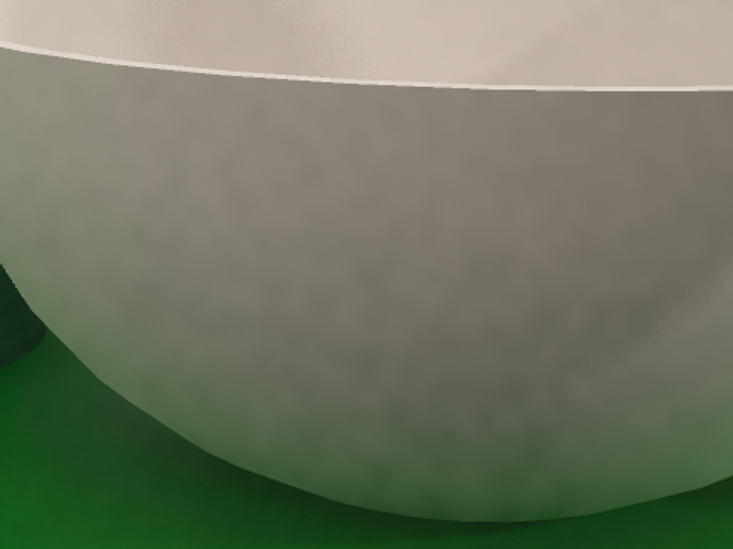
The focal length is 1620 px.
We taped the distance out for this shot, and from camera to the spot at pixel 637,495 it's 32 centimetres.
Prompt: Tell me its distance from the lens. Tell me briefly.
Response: Depth: 32 centimetres.

